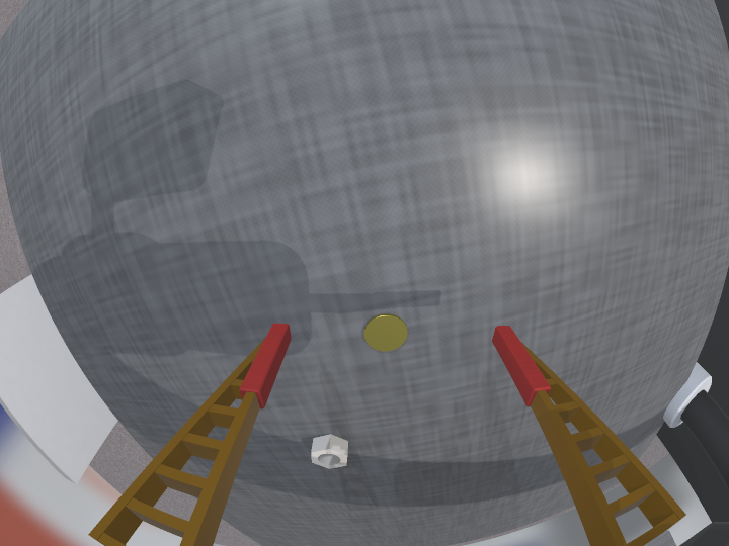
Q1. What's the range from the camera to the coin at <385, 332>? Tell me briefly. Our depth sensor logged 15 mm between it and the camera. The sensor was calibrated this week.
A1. It looks closer to 15 cm, so I'd double-check that 15 mm.

